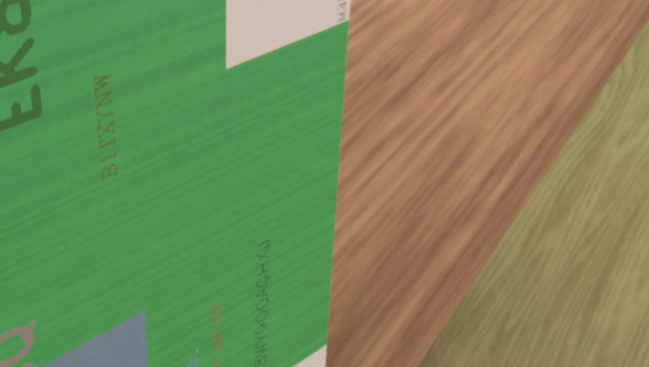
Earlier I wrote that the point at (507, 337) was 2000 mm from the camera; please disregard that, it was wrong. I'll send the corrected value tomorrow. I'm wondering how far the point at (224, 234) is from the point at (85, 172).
Straight line: 42 mm.
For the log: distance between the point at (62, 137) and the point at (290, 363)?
I'd say 101 mm.
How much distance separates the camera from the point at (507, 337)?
Roughly 1720 mm.
